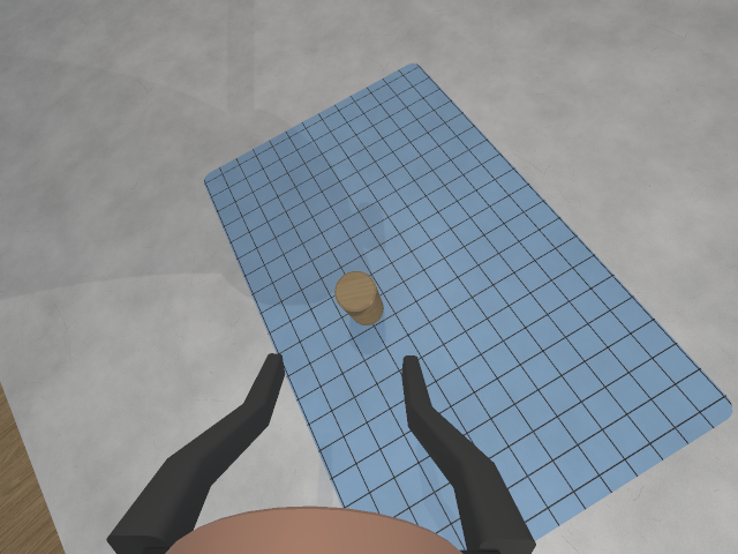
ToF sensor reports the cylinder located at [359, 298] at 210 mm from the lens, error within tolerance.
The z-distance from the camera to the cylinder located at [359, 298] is 210 mm.
